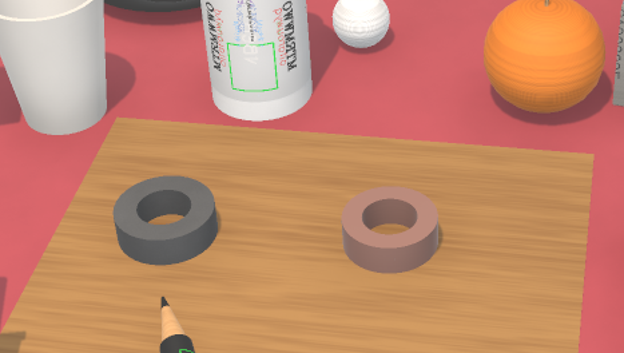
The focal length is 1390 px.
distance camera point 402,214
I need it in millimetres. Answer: 809 millimetres
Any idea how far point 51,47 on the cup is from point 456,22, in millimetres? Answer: 296 millimetres
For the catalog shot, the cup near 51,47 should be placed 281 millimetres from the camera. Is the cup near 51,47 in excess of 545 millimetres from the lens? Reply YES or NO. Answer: YES
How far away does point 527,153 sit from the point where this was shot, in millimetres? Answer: 862 millimetres
